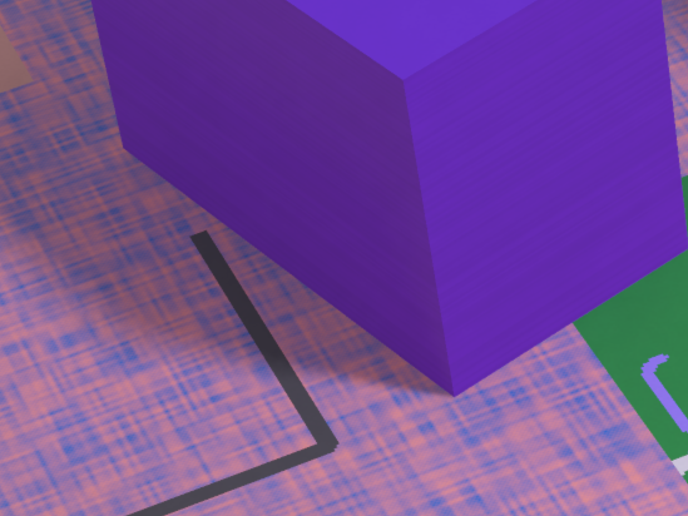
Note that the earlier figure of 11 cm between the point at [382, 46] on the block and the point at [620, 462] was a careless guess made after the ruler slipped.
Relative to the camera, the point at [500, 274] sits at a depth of 76 cm.
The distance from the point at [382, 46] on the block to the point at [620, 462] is 8 cm.
